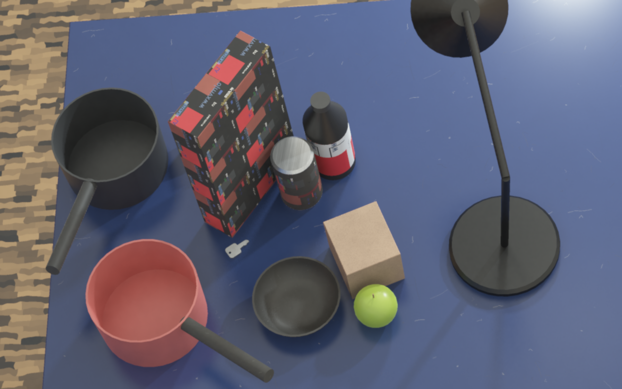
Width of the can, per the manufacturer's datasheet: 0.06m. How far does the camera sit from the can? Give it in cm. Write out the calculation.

Physical size ≈ 6.0 cm (your figure)
Edges: (276, 178), (317, 168)
Size in pixels = √((317 − 276)² + (178 − 168)²) = 42 px
Focal length ≈ 1970 px
Depth = focal length × physical size ÷ size in pixels = 1970 × 6.0 ÷ 42 = 281.4 cm
